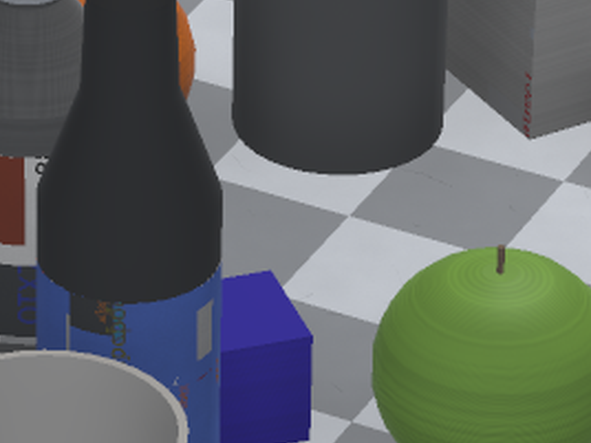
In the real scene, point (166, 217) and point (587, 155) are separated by 0.3 metres, point to point.
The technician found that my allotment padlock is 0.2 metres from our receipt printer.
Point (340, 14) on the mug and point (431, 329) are 0.2 metres apart.
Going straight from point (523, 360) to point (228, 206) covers 0.2 metres.
